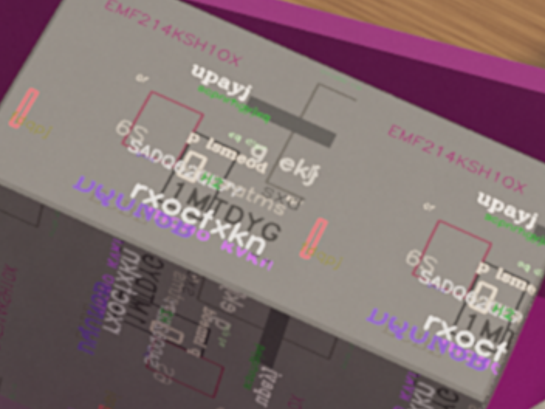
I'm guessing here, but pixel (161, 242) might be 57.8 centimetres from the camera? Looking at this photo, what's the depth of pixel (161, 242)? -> 81.8 centimetres
